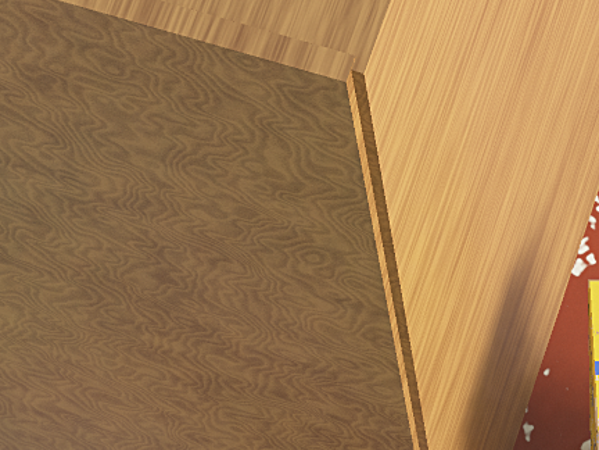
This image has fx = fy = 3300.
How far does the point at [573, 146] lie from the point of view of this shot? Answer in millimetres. 1295
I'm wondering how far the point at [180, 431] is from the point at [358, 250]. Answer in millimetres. 271
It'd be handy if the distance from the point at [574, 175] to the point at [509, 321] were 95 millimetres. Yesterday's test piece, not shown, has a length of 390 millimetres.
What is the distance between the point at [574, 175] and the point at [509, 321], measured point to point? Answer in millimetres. 94
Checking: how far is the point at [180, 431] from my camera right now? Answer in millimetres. 1215
